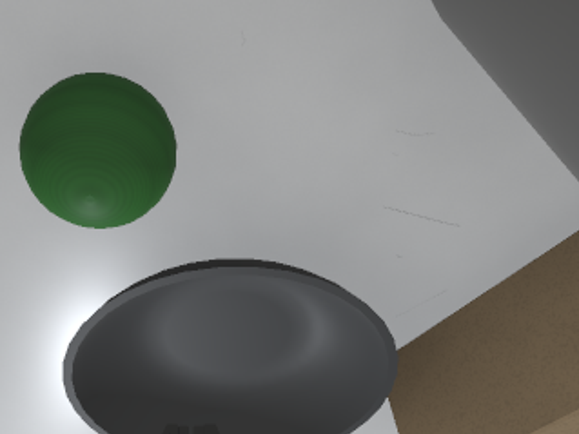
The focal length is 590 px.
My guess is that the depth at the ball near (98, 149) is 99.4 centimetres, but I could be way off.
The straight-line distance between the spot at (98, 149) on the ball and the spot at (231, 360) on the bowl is 11.9 centimetres.
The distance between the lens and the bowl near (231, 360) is 21.6 centimetres.
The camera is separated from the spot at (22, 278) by 18.3 centimetres.
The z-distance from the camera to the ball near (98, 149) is 11.9 centimetres.
